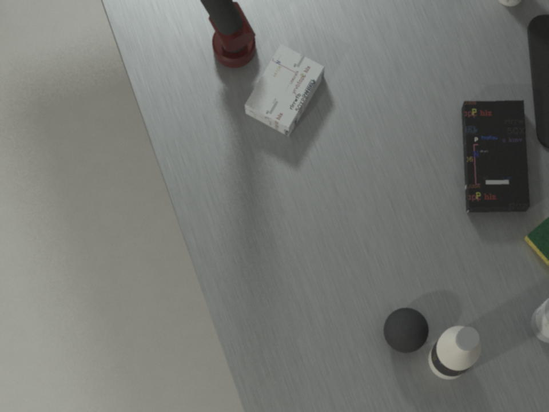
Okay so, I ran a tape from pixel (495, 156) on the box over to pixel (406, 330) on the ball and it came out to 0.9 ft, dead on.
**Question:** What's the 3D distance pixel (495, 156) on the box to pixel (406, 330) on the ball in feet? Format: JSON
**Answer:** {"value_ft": 0.9}

